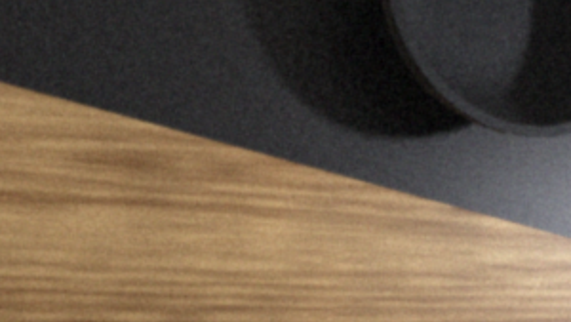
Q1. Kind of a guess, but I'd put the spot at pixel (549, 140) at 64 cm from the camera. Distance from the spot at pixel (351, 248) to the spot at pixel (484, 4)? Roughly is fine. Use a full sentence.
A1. Measured in 3D, the distance from the spot at pixel (484, 4) to the spot at pixel (351, 248) is 9 cm.

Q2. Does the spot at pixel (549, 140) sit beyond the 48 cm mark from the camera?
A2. no

